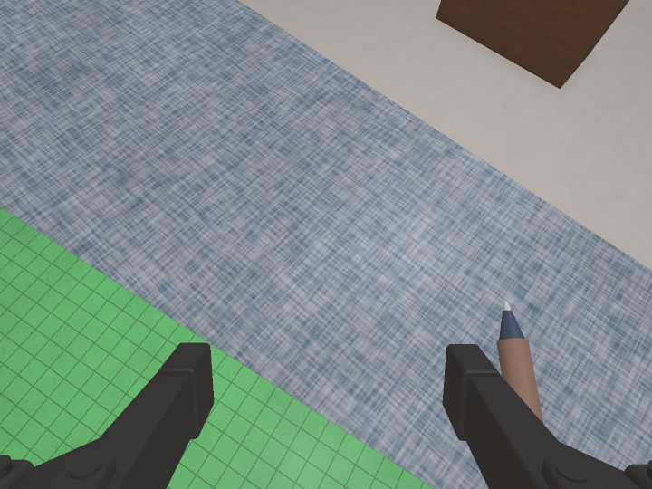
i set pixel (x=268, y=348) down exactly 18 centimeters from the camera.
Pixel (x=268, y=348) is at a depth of 18 centimeters.
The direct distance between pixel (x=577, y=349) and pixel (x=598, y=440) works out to 3.8 centimeters.
